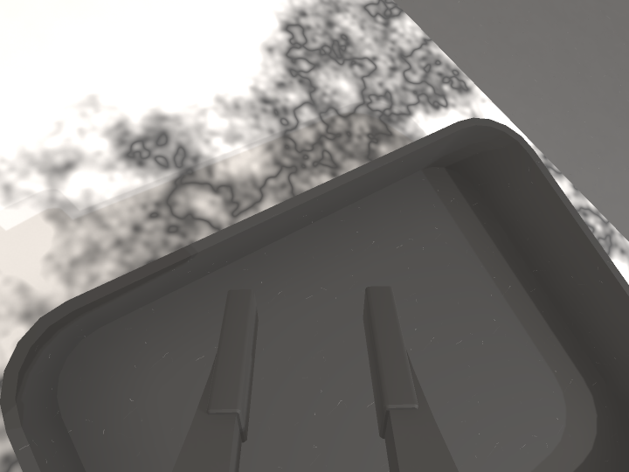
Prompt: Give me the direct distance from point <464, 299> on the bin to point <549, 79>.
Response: ~129 cm

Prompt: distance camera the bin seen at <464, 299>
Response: Its depth is about 25.7 cm.

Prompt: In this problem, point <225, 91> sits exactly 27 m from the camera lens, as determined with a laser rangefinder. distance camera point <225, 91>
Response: That 27 m doesn't fit this picture. I'd estimate 26.7 cm.

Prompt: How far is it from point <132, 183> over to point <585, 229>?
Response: It's about 23.6 cm.

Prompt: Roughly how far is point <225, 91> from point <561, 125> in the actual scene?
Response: They're about 124.7 cm apart.

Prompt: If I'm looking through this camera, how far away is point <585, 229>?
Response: Depth: 23.2 cm.

